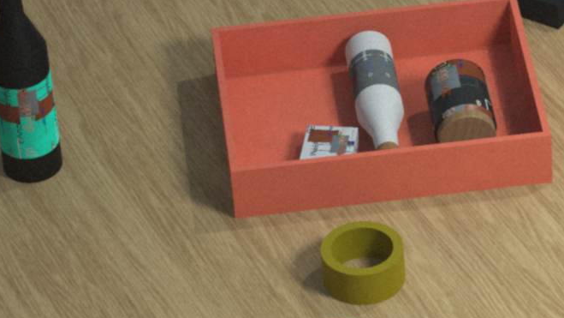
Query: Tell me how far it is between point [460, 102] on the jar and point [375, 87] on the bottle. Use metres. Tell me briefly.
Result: Going straight from point [460, 102] on the jar to point [375, 87] on the bottle covers 0.13 metres.
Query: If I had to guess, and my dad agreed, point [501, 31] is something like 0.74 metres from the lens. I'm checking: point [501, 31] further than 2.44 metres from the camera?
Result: Yes.
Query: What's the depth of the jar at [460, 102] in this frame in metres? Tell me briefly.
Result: Seen from the camera, the jar at [460, 102] lies at a depth of 4.35 metres.
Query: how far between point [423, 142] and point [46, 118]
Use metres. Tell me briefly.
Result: The direct distance between point [423, 142] and point [46, 118] works out to 0.48 metres.
